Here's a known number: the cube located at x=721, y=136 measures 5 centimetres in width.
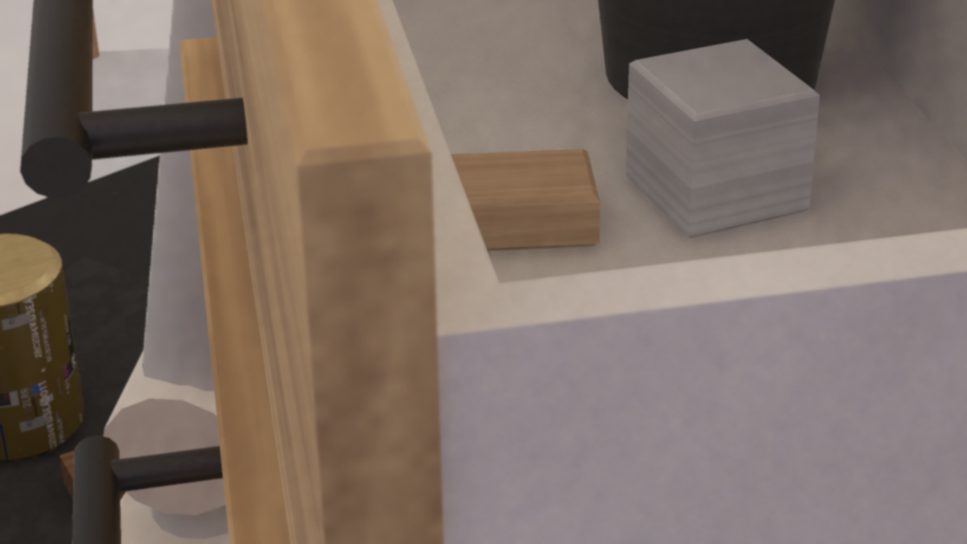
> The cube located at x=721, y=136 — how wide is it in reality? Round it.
5 centimetres
